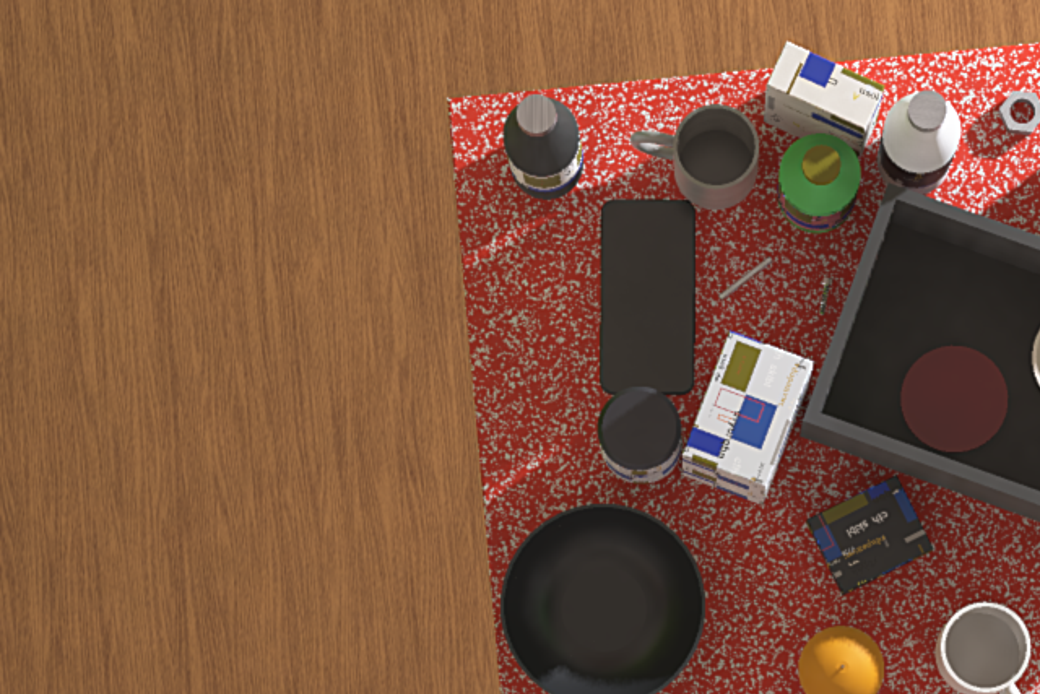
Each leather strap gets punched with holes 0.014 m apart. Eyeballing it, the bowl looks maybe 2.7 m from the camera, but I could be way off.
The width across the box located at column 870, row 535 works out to 0.08 m.
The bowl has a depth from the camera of 3.55 m.
